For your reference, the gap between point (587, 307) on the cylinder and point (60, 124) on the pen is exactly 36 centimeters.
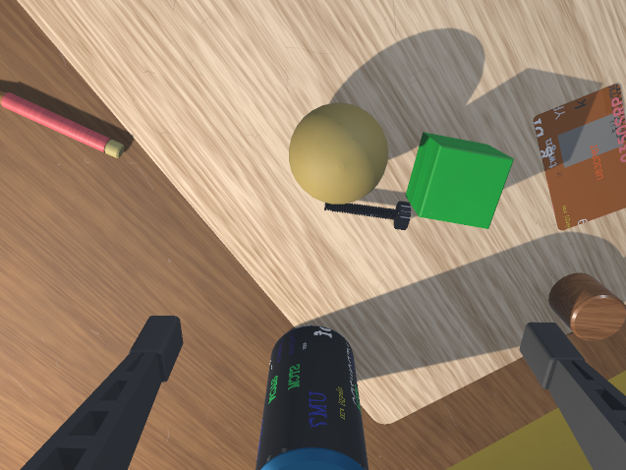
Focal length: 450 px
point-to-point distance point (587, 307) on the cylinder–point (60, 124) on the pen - 36 centimeters
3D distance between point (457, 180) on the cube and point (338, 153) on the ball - 7 centimeters
